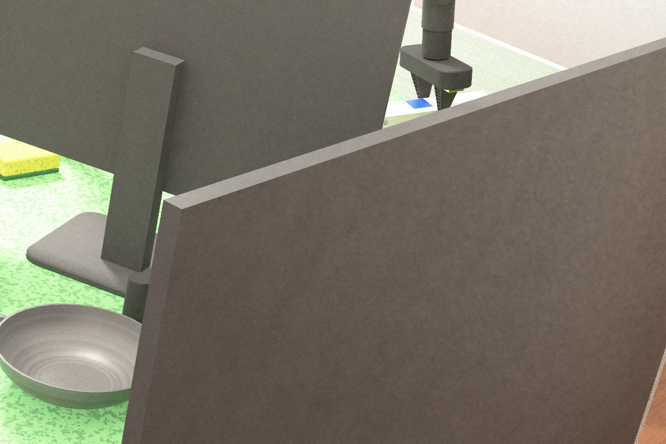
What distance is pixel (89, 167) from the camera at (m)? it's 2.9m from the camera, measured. 2.9
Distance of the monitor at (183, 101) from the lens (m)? 2.45
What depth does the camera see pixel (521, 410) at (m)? 2.8
